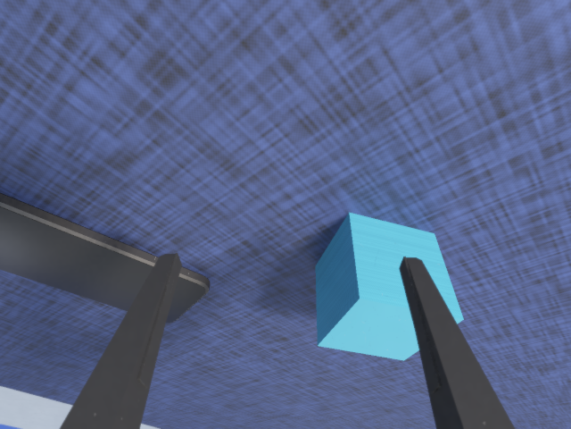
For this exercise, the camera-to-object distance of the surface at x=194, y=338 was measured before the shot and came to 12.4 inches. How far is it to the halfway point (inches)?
6.2

